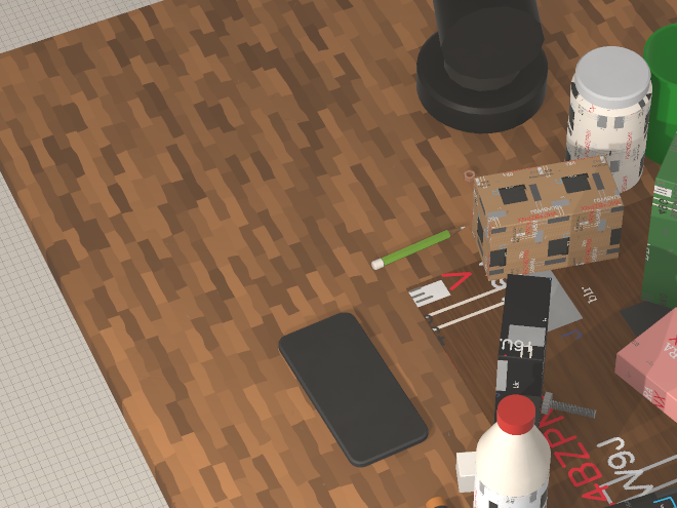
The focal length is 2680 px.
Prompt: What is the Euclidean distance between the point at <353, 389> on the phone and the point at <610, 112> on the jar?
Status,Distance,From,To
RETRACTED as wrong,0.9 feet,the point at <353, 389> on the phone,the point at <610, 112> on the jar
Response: Roughly 1.1 feet.

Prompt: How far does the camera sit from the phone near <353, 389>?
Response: Roughly 7.7 feet.

